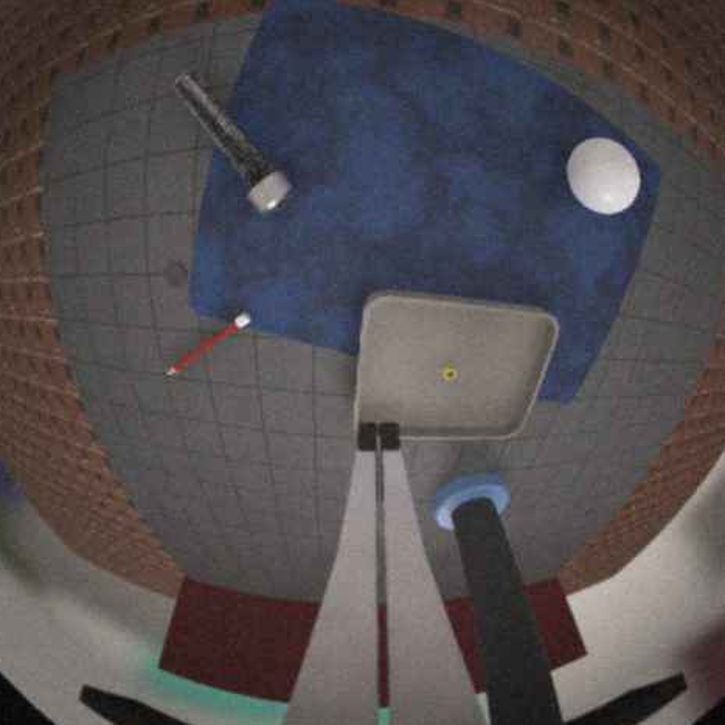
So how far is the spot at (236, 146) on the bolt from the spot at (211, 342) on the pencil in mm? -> Roughly 148 mm in a straight line.
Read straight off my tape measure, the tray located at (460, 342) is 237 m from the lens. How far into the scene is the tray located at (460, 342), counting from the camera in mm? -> About 237 mm, going by the photo. Is 237 m a typo?
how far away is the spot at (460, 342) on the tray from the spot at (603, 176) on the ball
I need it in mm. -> Roughly 164 mm.
